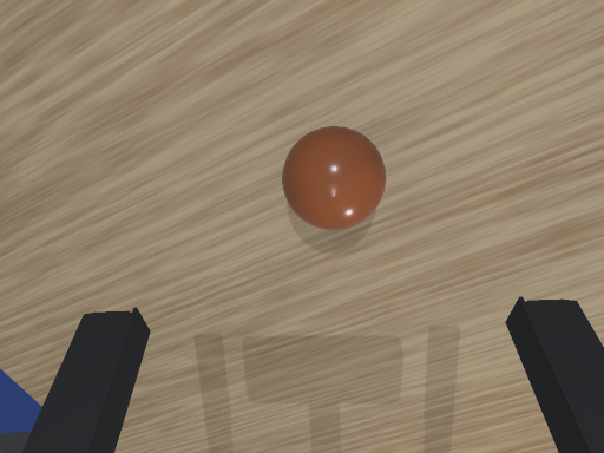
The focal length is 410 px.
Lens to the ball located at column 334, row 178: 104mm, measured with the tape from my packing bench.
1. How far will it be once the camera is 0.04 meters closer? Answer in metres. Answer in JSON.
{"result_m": 0.064}
